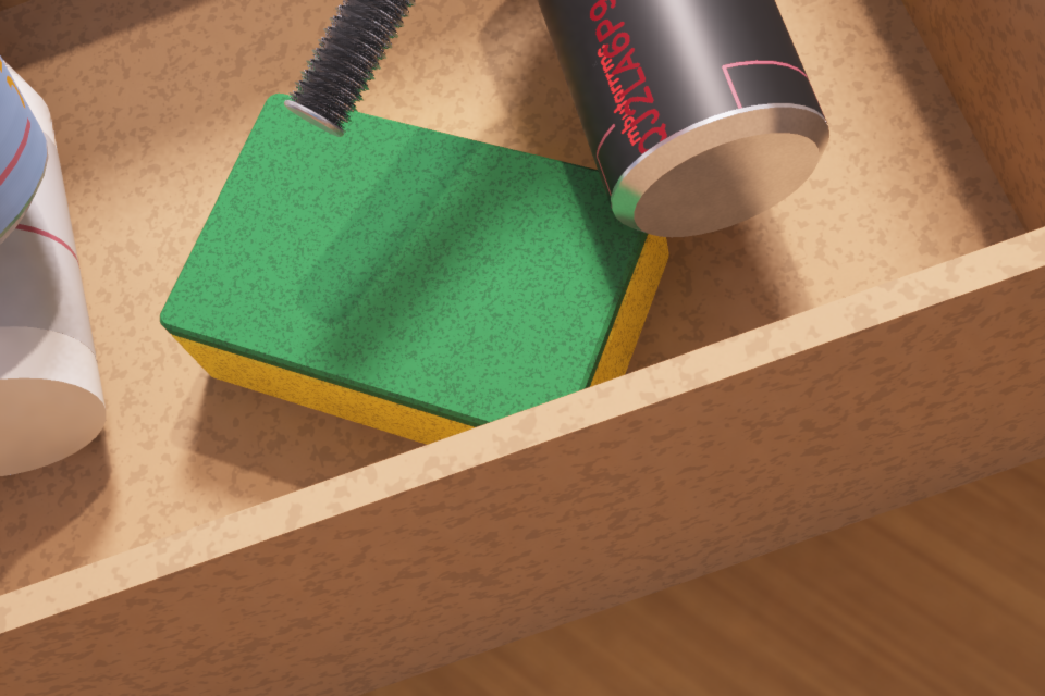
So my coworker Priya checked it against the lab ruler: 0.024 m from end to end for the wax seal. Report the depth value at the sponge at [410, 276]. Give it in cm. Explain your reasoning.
Physical size: about 8.0 cm
Edge pixels: (370, 426), (460, 137)
Apparent size = sqrt((460 - 370)^2 + (426 - 137)^2) = 303 px
Focal length: about 1440 px
Depth = focal length * physical size / apparent size = 1440 * 8.0 / 303 = 38.0 cm
